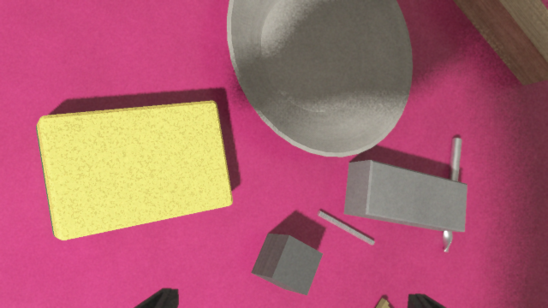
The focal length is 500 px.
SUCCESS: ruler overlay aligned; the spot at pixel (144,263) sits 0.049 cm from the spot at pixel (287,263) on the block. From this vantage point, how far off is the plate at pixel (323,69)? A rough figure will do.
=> approx. 38 cm
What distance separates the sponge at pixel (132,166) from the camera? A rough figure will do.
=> approx. 28 cm
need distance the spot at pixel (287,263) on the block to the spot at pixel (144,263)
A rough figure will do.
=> It looks closer to 9 cm, so I'd double-check that 0.049 cm.
